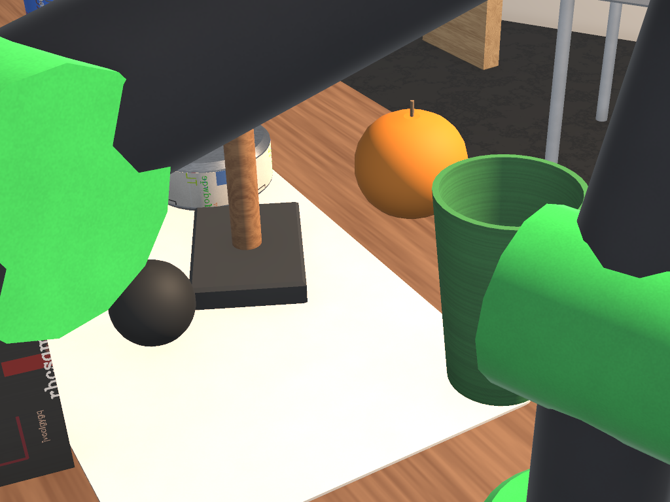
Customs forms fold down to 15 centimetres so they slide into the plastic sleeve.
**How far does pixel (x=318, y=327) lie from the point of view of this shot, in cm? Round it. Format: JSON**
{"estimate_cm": 55}

